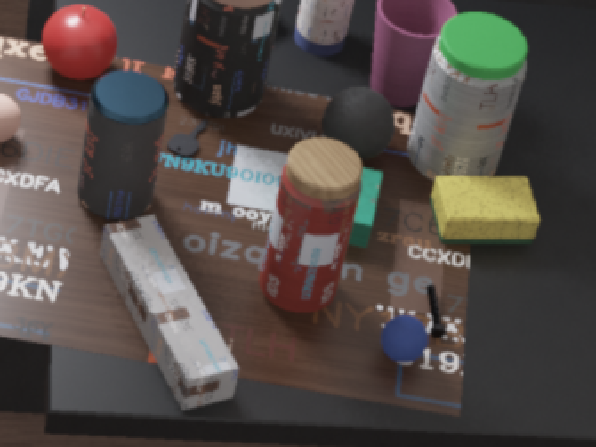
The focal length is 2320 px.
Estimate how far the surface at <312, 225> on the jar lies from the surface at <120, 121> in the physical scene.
roughly 0.18 m

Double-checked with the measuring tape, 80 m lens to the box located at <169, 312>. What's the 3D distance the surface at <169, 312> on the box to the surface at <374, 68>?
roughly 0.39 m

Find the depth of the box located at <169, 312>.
It looks closer to 1.9 m, so I'd double-check that 80 m.

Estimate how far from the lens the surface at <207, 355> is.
roughly 1.87 m

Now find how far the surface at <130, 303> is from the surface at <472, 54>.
roughly 0.37 m

